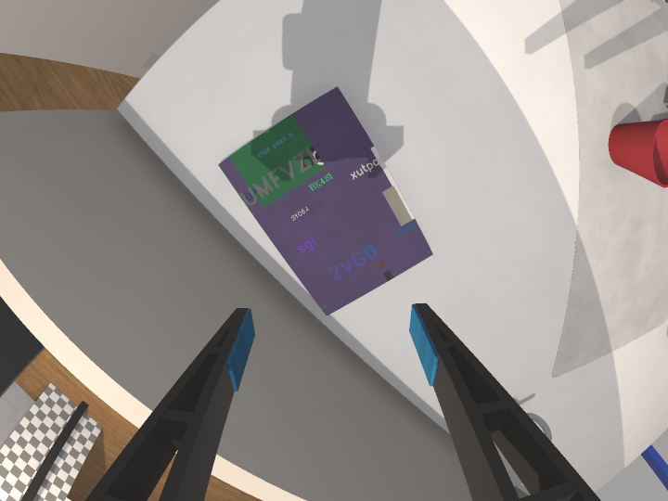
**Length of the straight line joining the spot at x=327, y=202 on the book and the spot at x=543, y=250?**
9.8 in

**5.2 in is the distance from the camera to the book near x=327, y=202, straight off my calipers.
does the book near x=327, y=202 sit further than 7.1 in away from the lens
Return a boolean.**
false

